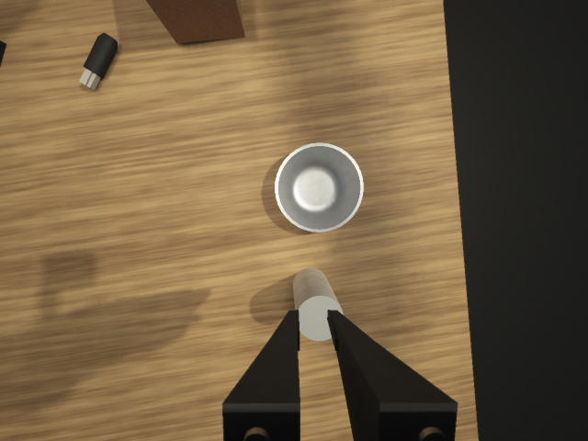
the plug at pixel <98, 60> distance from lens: 10.2 inches.
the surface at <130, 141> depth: 11.1 inches.
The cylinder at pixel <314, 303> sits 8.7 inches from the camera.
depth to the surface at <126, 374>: 12.1 inches.
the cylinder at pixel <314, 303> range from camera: 8.7 inches.
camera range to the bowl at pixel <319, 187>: 11.4 inches.
